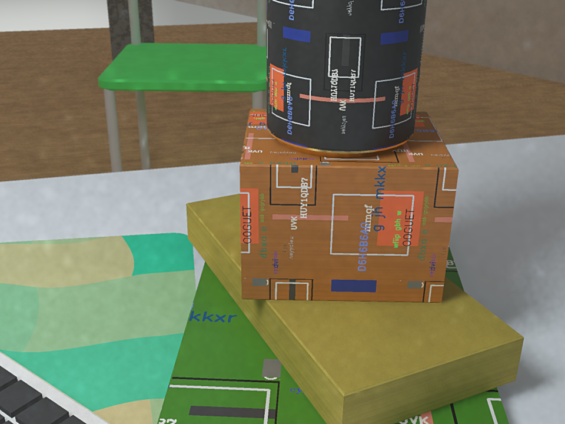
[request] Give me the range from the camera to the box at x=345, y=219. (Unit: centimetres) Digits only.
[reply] 33.2
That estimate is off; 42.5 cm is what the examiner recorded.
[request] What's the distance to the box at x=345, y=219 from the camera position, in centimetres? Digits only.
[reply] 42.5
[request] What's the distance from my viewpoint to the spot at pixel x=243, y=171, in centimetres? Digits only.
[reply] 41.2
